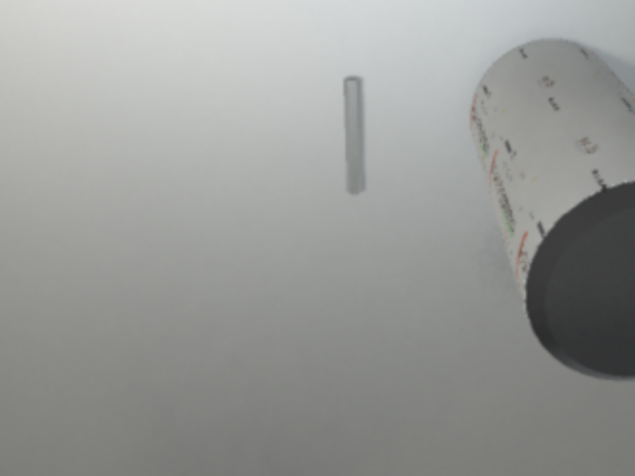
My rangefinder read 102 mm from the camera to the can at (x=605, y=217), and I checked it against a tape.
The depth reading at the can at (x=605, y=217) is 102 mm.
